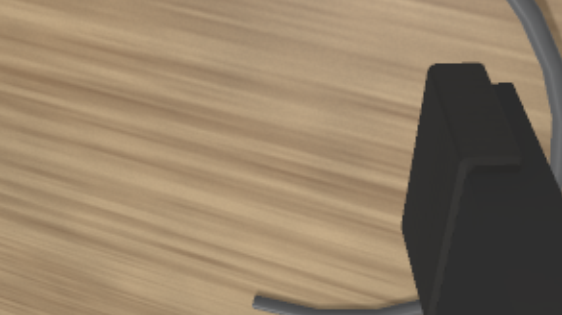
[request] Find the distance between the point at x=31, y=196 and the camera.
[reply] 0.302m.
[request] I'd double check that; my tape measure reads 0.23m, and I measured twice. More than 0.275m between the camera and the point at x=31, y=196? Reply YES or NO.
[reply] NO.
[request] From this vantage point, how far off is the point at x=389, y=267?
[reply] 0.21m.
